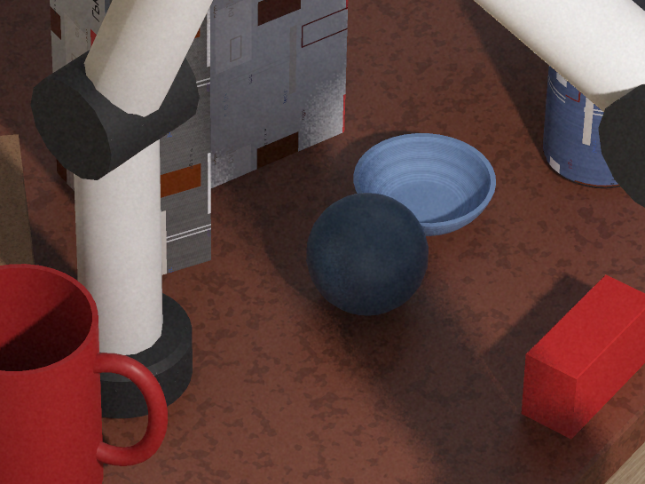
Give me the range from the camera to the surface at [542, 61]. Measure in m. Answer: 2.13
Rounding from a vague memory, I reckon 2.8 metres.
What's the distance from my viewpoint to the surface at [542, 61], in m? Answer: 2.13
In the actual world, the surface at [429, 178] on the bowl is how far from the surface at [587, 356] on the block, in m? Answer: 0.21
